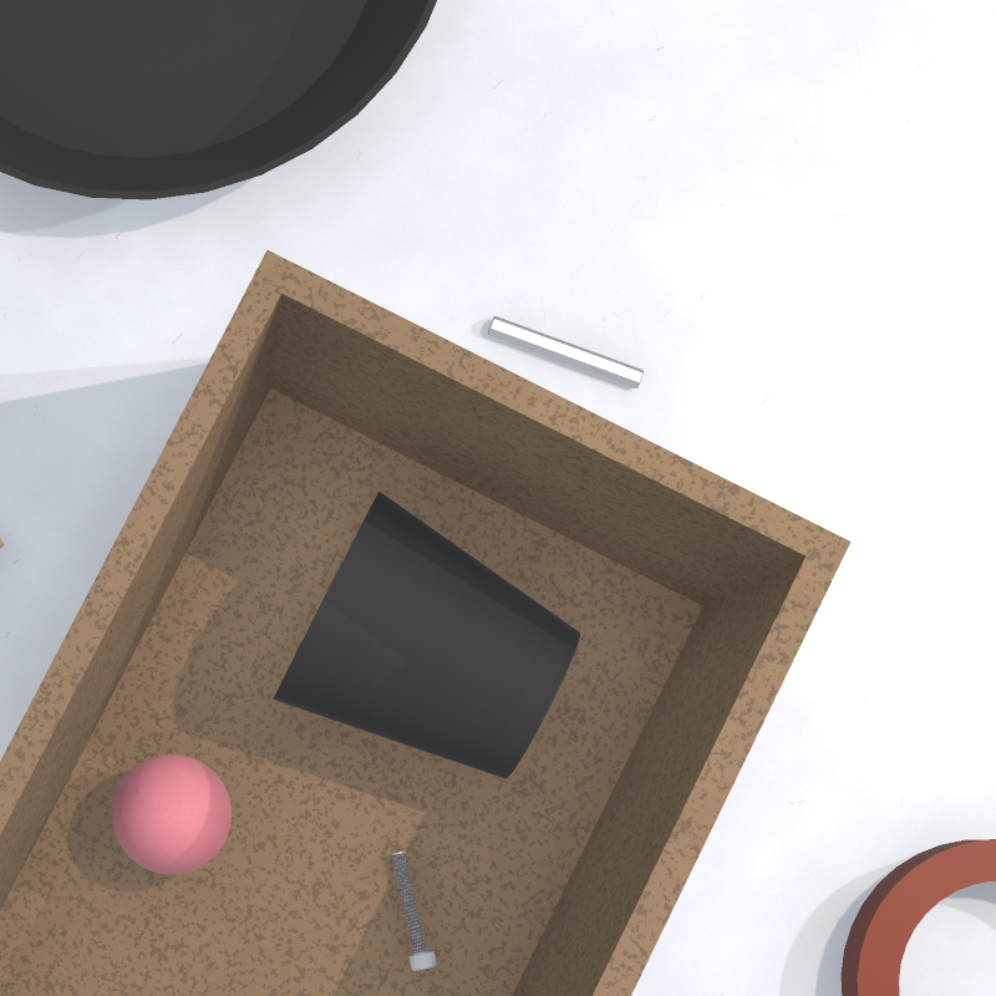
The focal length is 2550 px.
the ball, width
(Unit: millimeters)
42
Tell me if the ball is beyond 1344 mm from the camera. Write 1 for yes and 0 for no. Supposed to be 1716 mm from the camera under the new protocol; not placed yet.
0
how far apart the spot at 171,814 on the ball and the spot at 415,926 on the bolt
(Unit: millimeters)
103
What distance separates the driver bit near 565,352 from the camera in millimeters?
952
